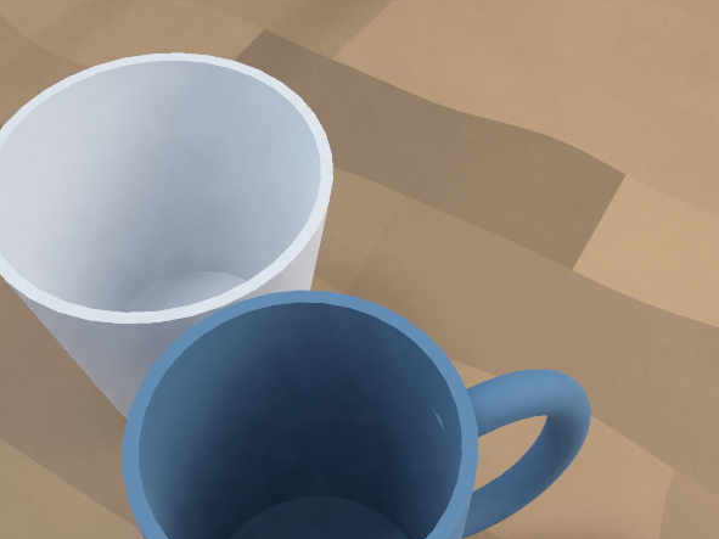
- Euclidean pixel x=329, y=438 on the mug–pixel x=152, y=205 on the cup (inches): 3.9
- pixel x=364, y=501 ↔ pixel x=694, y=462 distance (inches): 3.8
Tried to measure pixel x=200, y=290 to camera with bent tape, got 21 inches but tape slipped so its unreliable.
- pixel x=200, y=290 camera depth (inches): 12.5
